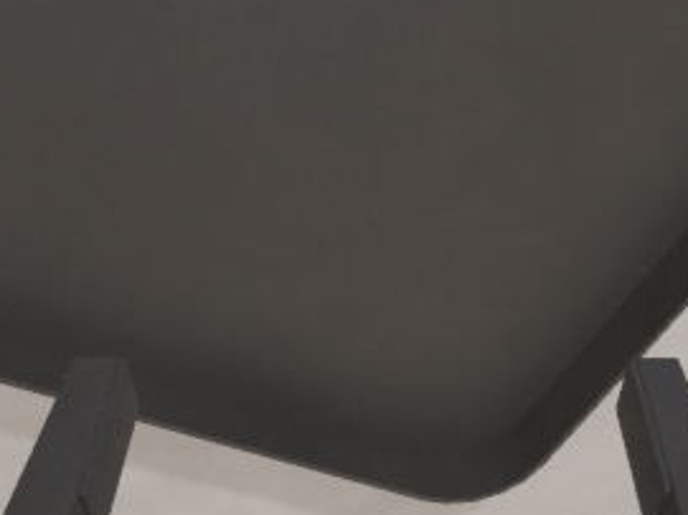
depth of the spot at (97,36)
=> ~0.197 metres
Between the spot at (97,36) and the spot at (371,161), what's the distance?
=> ~0.074 metres
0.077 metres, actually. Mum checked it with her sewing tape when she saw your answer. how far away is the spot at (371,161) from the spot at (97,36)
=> 0.077 metres
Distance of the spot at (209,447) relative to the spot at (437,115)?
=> ~0.14 metres
